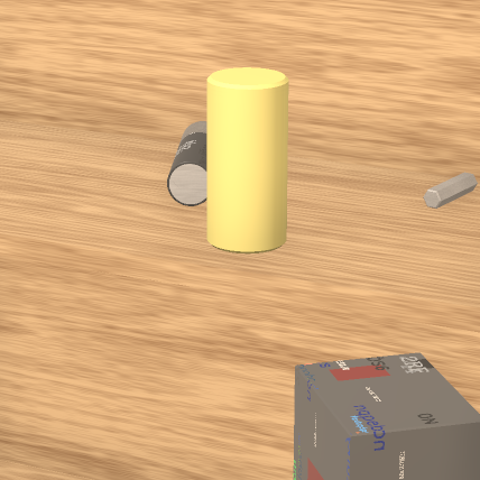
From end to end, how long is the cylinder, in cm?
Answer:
About 7.7 centimeters
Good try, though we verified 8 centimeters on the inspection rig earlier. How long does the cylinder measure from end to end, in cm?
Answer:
8 centimeters
